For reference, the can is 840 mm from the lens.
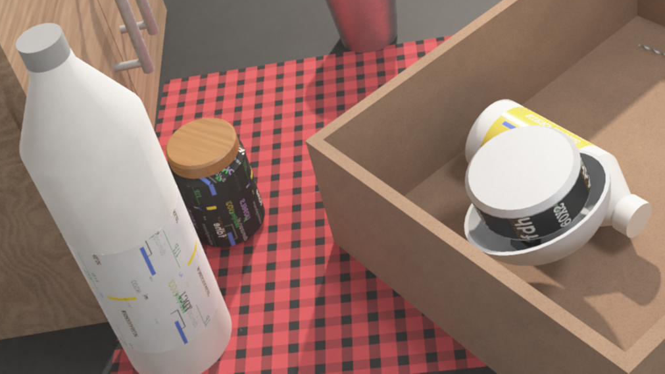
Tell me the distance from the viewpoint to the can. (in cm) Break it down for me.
Distance = 84.0 cm (your figure)
There's nothing to calculate: the depth is 84.0 cm.
